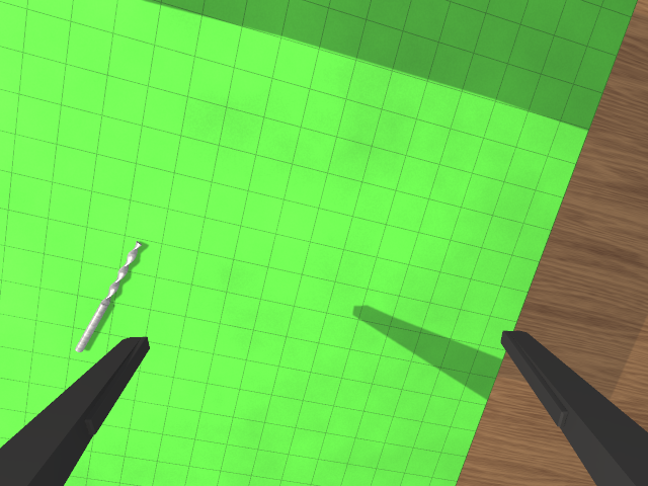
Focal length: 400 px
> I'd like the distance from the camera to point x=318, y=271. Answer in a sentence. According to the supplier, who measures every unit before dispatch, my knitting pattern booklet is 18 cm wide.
It's 20.2 cm away.
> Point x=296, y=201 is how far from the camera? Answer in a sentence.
The depth is 19.3 cm.
